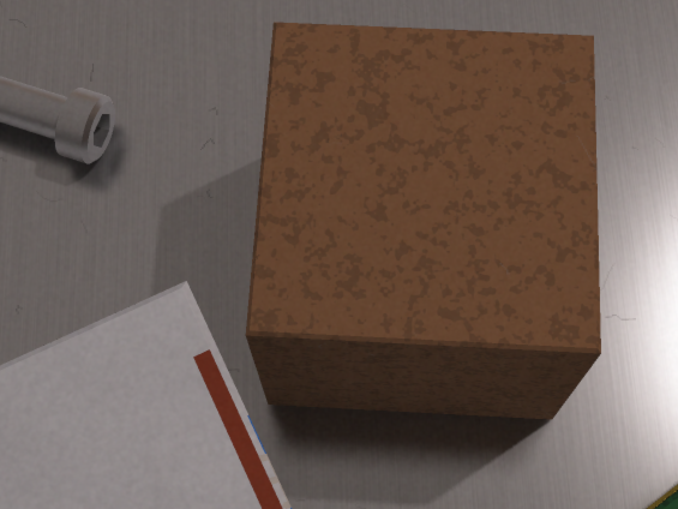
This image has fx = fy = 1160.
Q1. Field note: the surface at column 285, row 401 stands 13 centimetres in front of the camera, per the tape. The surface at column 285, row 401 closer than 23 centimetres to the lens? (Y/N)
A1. Y

